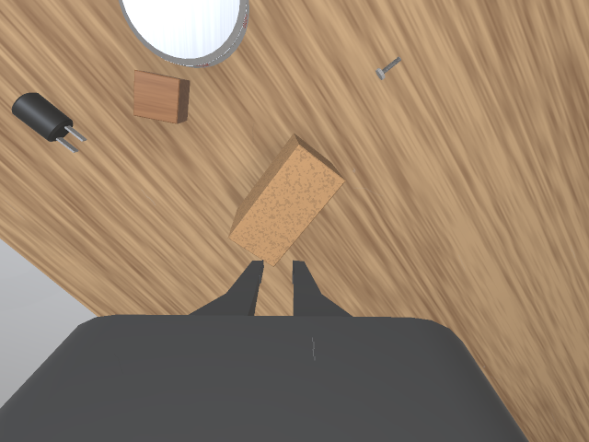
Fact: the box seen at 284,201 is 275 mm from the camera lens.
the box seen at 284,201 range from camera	275 mm
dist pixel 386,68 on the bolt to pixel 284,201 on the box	162 mm
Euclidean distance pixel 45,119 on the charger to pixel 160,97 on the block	109 mm
